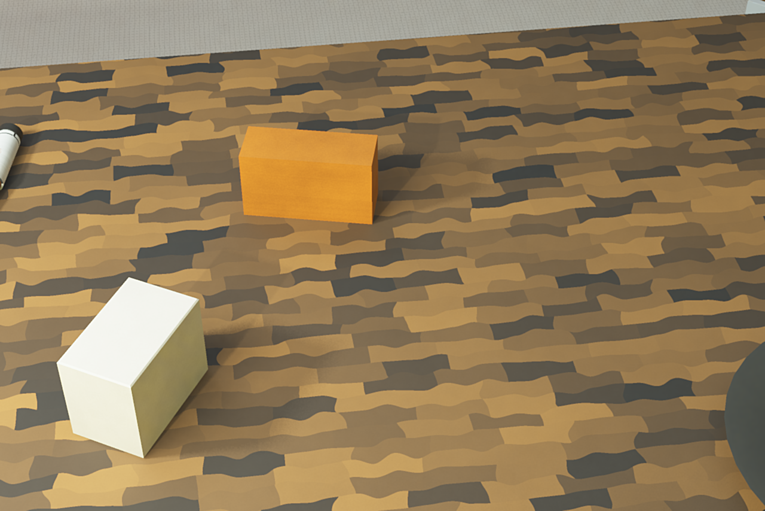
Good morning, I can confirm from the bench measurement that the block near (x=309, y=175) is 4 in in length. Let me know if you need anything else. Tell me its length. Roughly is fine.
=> 4 in
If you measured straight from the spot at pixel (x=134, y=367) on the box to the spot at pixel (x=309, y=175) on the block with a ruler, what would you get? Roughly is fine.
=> 9 in
